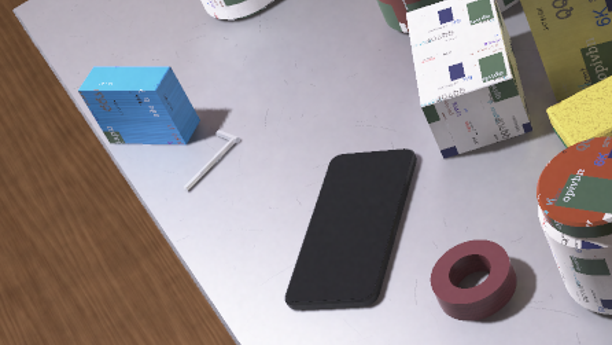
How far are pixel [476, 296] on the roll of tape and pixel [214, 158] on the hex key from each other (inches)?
12.9 inches.
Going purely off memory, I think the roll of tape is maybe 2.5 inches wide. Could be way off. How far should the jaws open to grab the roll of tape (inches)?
2.3 inches.
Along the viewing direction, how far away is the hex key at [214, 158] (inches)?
53.4 inches.
